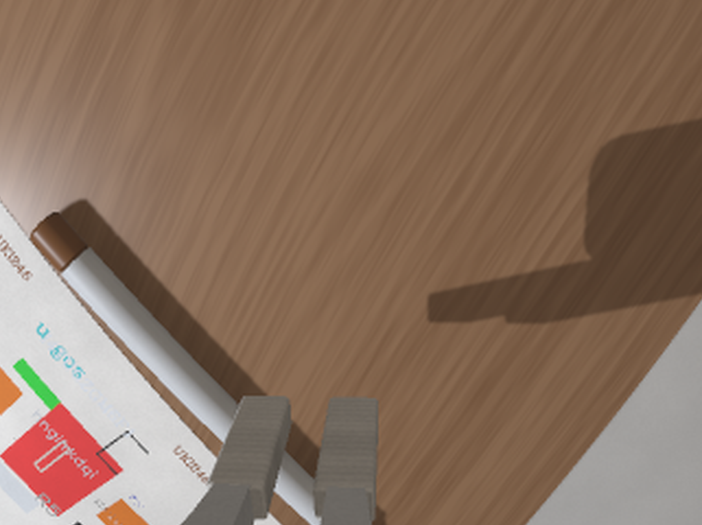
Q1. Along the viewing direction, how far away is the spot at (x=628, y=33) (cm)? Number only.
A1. 14.2

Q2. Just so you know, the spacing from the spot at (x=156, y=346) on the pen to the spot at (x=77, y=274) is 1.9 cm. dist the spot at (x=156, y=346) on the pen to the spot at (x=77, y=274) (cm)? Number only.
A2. 1.9

